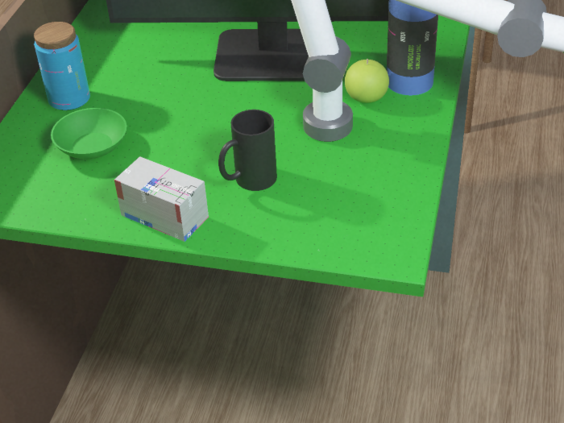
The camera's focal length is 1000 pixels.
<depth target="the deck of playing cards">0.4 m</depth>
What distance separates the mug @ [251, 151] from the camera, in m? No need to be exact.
1.6
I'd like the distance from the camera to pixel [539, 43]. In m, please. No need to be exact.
1.5
